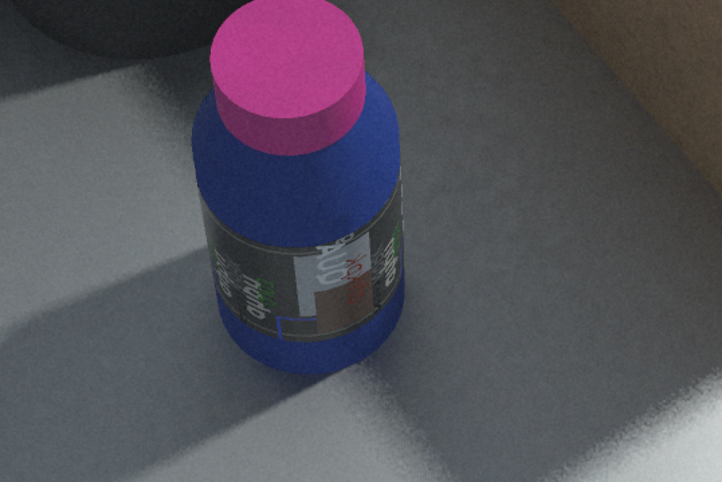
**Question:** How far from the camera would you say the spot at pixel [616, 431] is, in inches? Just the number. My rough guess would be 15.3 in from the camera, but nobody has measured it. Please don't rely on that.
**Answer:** 20.9

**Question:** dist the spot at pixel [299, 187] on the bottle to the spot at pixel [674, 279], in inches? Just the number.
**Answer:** 4.3

